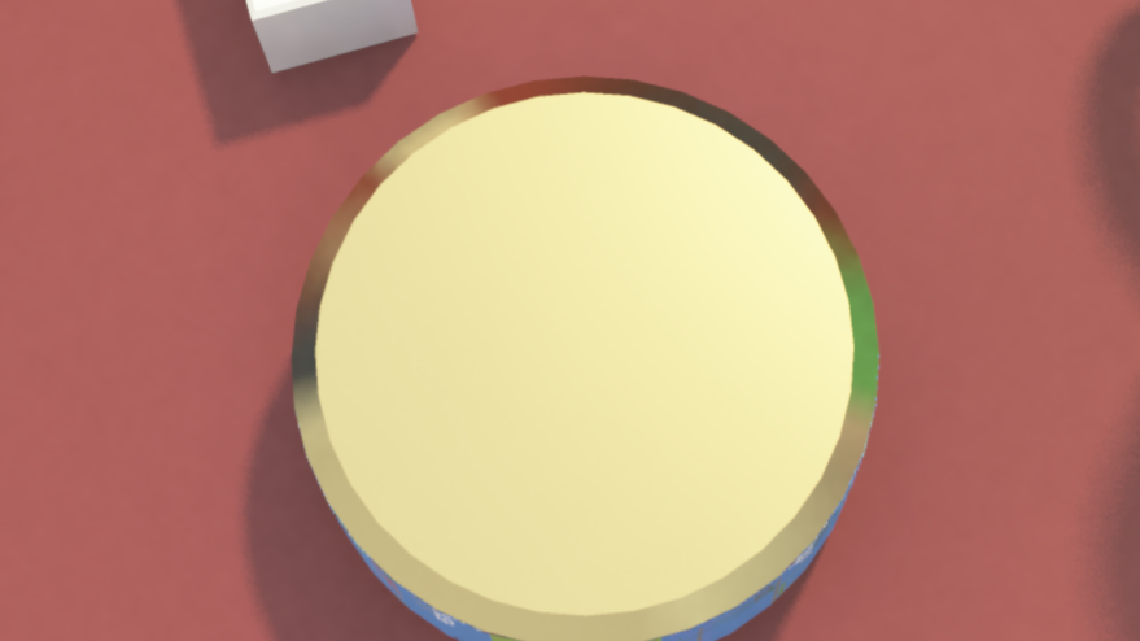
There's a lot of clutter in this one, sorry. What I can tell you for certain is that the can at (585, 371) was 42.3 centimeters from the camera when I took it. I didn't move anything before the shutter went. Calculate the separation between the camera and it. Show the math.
Depth: about 42.3 cm (your figure)
So the depth is 42.3 cm.
